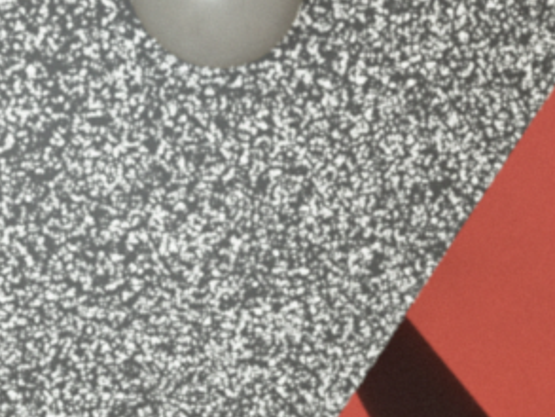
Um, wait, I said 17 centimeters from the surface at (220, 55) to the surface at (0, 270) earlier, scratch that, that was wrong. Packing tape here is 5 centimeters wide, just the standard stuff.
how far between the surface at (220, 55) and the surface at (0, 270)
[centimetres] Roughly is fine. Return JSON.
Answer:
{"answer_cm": 16}
